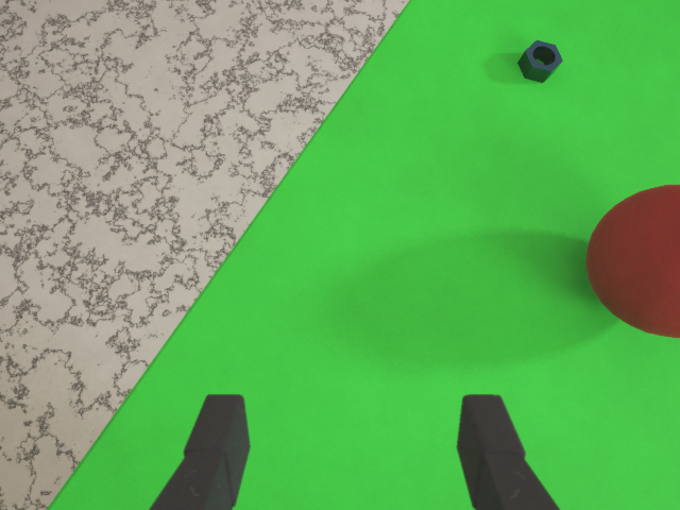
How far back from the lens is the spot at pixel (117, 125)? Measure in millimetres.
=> 1199 mm
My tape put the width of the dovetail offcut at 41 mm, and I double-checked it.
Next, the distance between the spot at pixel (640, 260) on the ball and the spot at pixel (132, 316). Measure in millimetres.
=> 1073 mm
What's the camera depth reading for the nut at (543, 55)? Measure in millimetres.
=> 265 mm
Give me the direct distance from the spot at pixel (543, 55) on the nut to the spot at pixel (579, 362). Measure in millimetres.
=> 174 mm
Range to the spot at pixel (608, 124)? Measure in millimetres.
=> 259 mm
